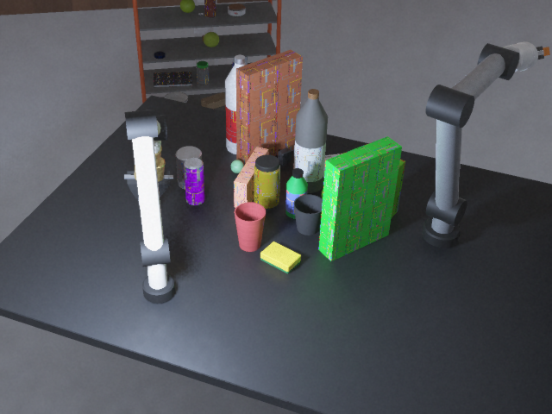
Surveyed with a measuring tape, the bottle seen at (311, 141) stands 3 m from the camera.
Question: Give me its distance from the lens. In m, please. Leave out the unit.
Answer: 3

